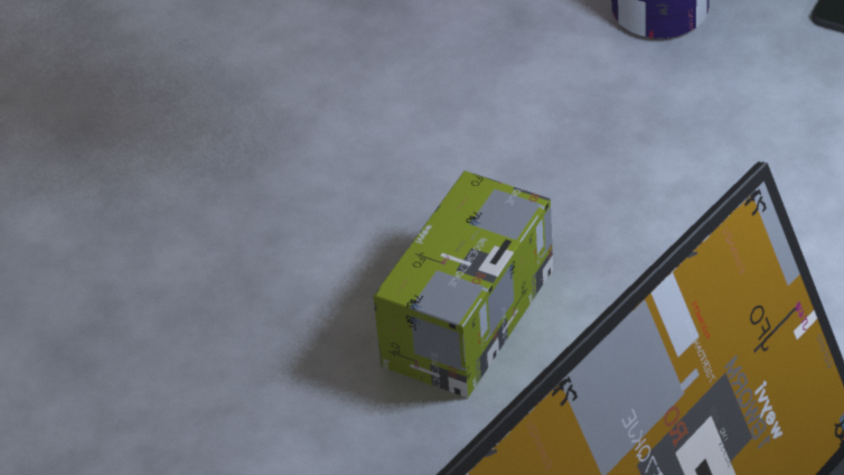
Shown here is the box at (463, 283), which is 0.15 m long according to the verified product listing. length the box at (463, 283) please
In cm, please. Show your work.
Real size ~ 15.0 cm (from the question)
So the length is 15.0 cm.
